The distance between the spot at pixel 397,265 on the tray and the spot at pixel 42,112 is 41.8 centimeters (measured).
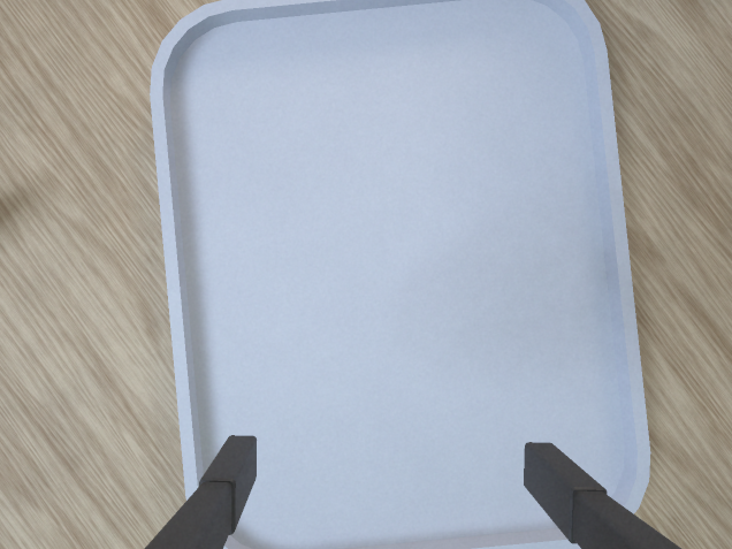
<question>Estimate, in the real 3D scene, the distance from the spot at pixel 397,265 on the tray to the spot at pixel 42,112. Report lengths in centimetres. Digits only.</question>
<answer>41.8</answer>
